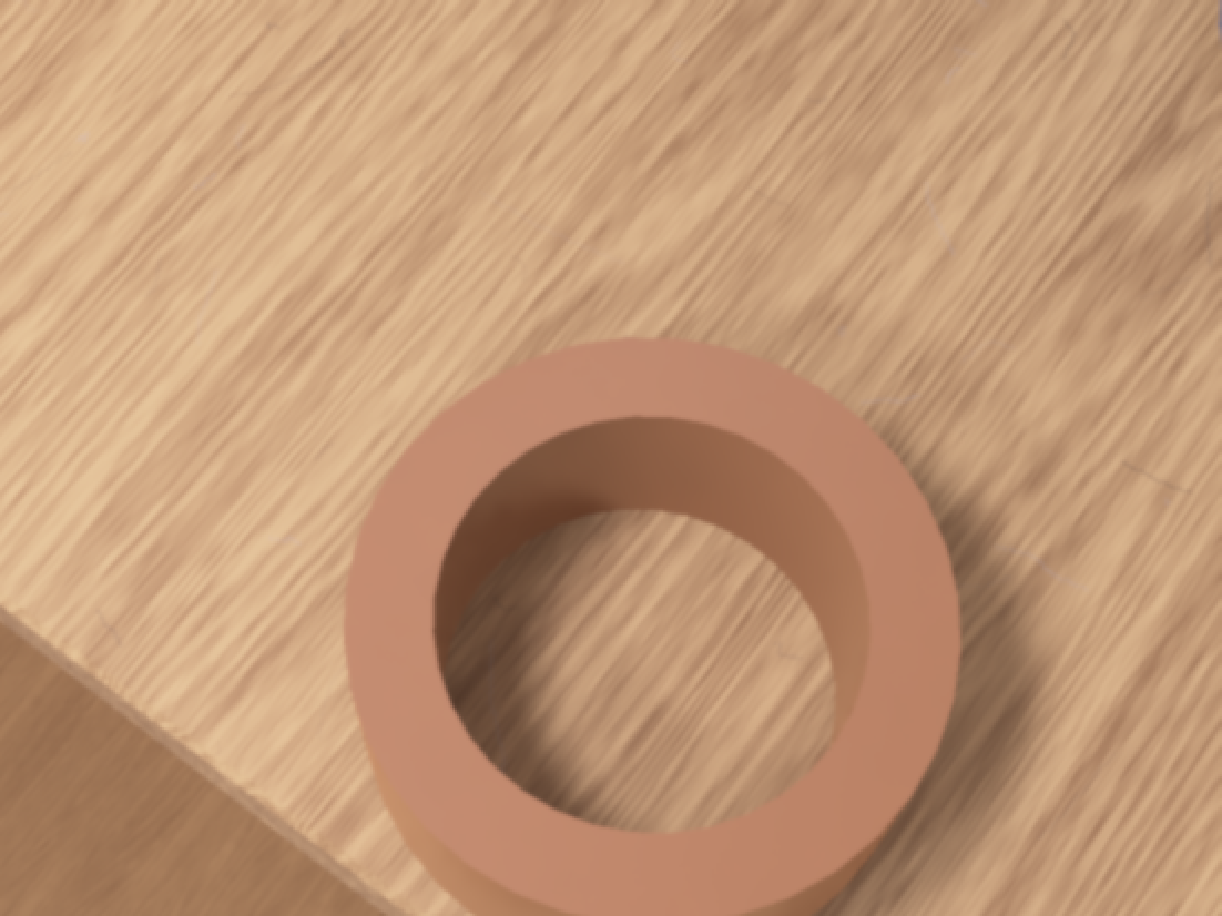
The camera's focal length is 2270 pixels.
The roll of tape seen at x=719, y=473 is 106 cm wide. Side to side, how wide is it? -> It looks closer to 106mm, so I'd double-check that 106 cm.
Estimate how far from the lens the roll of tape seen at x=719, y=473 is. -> around 425mm
